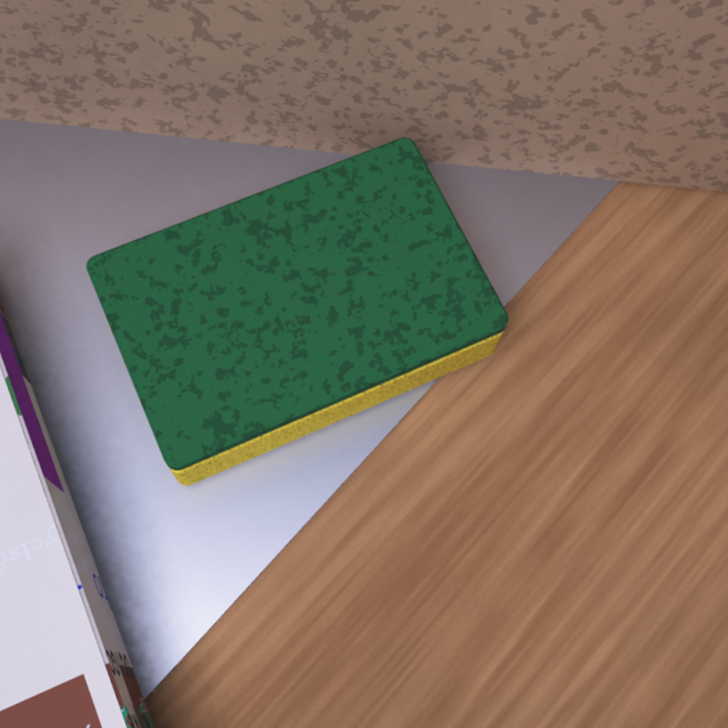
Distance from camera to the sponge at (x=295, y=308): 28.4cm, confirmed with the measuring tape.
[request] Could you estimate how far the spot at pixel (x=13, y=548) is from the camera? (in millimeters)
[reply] 254 millimetres
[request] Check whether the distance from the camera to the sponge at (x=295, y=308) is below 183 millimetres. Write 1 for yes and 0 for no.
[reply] 0
